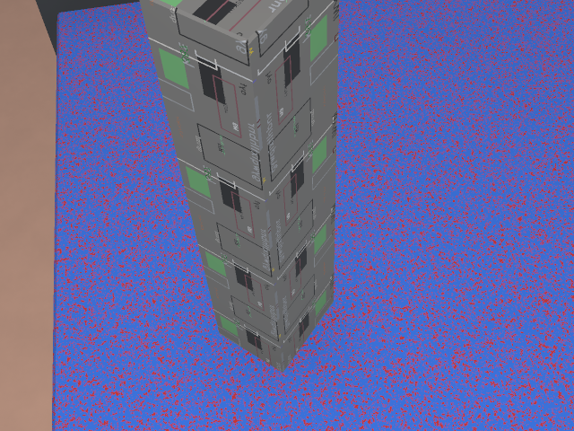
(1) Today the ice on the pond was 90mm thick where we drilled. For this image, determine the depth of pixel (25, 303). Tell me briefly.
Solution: Estimated at 1169mm.
